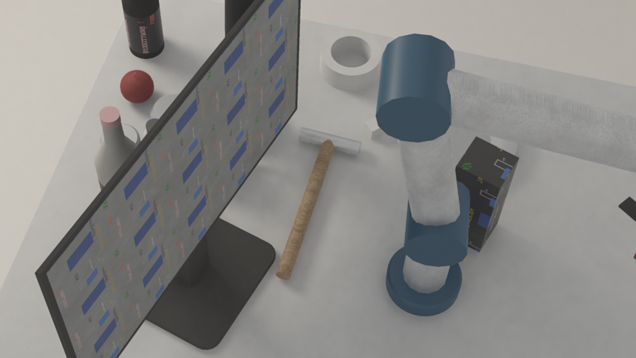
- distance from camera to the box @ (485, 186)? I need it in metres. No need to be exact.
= 1.7
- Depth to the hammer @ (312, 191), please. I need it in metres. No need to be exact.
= 1.9
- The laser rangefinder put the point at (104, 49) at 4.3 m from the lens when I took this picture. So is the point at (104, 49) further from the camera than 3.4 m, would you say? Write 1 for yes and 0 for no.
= 1
